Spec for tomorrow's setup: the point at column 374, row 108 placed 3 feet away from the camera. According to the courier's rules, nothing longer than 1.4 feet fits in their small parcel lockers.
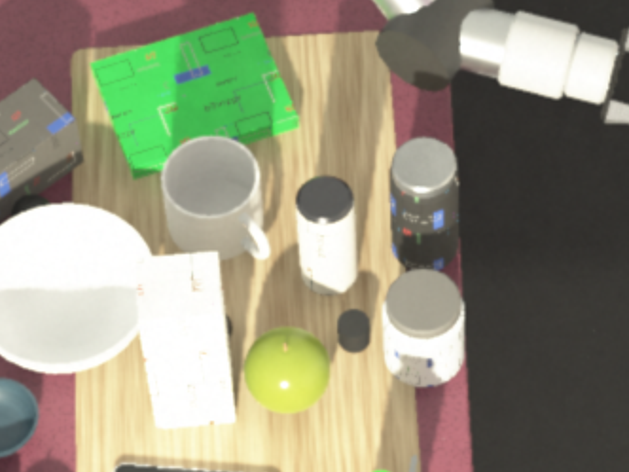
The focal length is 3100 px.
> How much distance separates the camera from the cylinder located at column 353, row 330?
9.4 feet
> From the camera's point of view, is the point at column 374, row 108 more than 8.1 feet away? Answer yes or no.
yes
